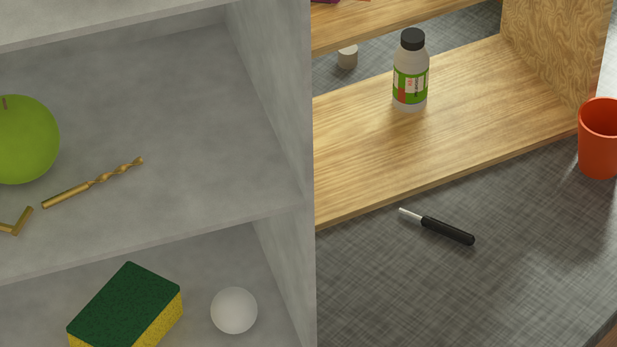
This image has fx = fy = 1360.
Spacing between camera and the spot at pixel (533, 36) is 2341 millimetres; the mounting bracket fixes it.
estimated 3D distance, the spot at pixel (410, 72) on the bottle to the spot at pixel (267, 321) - 719 millimetres
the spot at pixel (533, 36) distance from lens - 2341 millimetres
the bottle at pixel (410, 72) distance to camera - 2246 millimetres
